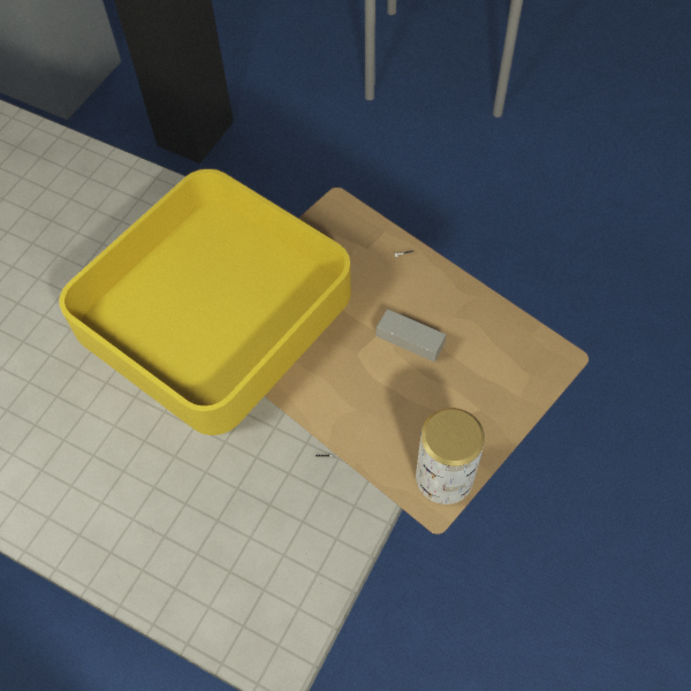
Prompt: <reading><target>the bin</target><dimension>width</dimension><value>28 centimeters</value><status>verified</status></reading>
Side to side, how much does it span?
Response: 28 centimeters.

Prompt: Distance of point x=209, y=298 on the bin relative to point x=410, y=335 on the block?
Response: 26.9 centimeters.

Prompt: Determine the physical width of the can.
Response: 6.3 centimeters.

